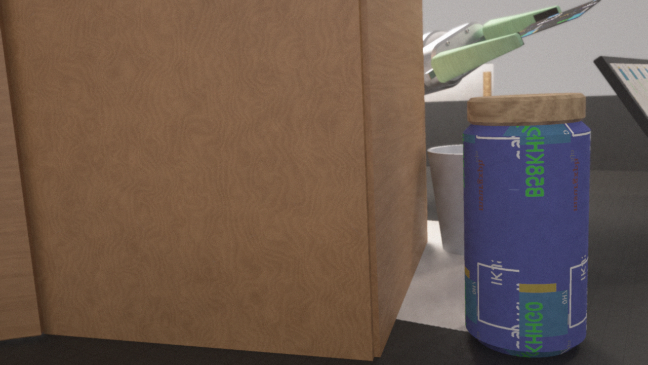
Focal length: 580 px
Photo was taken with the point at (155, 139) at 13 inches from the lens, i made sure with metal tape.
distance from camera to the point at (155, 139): 13 inches
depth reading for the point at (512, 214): 12 inches
